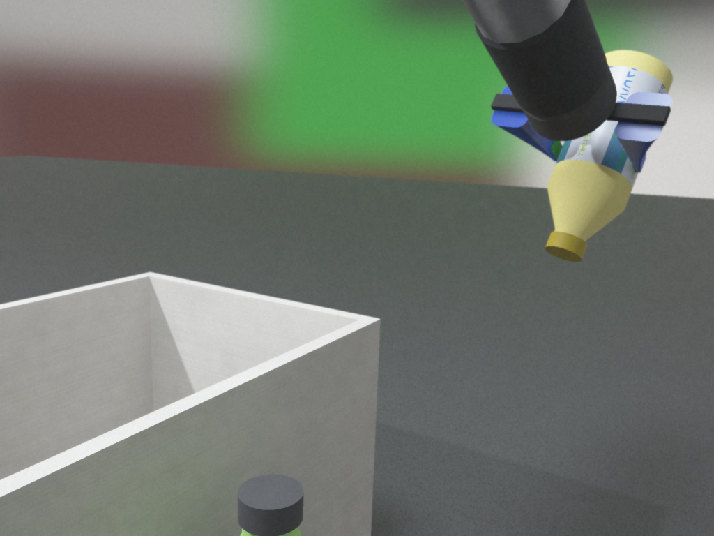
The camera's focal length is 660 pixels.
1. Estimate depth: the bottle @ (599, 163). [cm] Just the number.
51.4
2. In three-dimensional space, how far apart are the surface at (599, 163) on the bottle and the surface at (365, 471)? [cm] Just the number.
30.7
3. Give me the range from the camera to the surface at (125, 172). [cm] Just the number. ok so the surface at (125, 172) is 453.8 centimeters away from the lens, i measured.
453.8
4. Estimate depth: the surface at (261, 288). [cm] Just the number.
149.5
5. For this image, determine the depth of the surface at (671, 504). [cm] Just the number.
67.7
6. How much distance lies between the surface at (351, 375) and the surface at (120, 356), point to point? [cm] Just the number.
25.1
